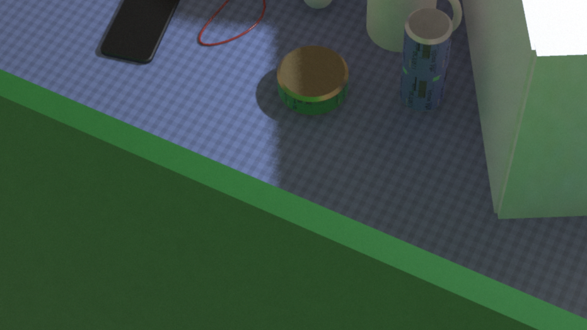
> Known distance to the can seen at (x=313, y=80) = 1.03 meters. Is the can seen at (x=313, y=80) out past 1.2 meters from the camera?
no
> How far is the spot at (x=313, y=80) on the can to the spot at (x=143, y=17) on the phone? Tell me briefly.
Straight line: 0.2 meters.
